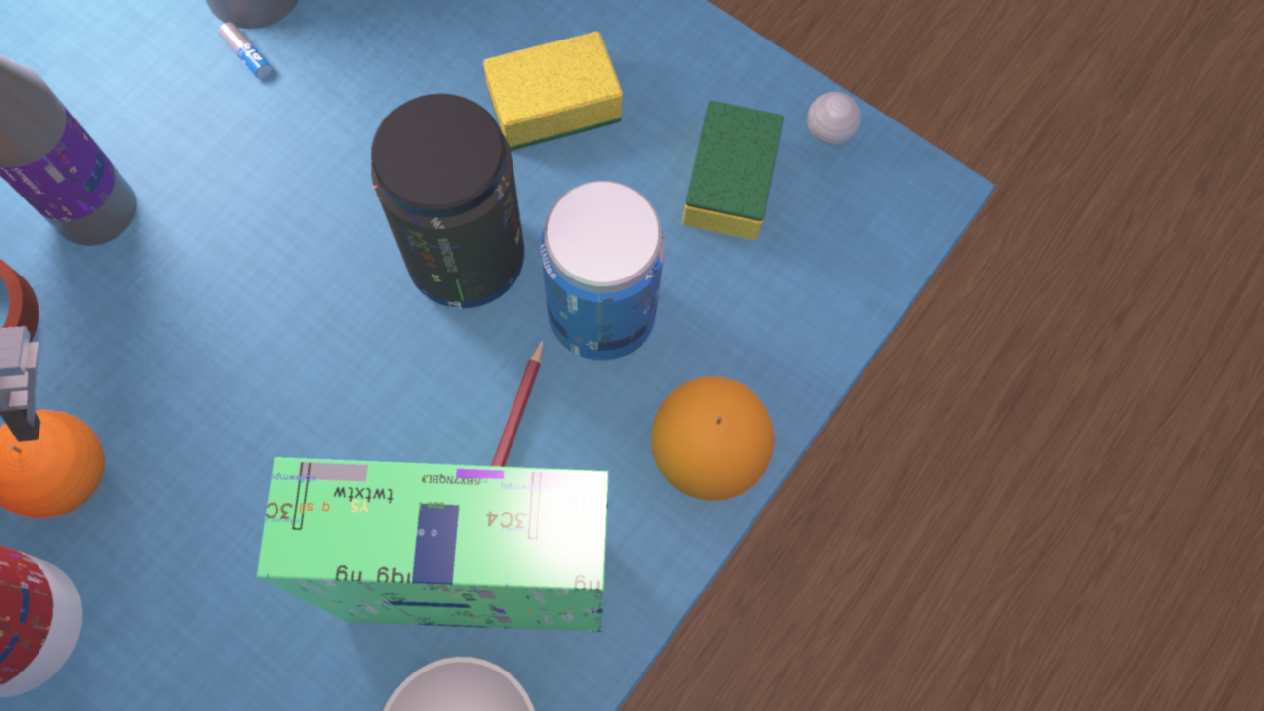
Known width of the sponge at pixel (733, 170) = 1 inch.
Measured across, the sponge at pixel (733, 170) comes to 1 inch.
